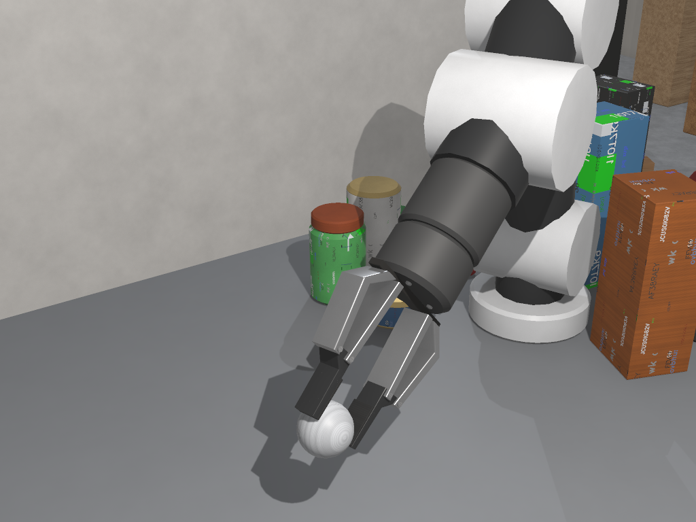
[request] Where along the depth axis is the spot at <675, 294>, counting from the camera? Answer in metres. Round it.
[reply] 0.83 m.
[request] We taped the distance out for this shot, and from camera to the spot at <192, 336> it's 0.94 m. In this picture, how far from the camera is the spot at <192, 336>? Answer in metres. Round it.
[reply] 0.94 m.
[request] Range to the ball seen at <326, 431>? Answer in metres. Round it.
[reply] 0.61 m.
